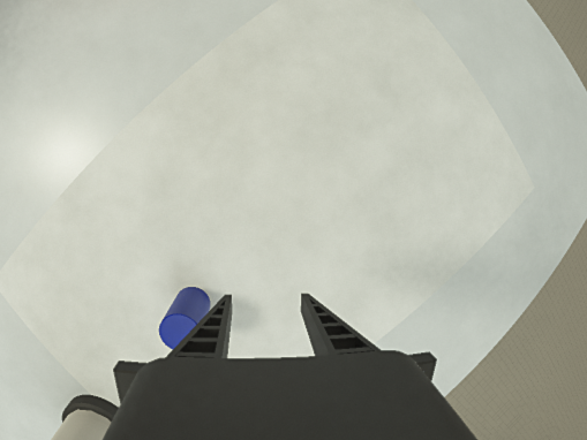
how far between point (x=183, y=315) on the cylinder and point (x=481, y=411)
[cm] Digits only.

174.3

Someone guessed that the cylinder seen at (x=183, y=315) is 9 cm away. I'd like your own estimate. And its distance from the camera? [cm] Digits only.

24.3

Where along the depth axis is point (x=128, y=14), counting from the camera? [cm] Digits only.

26.1

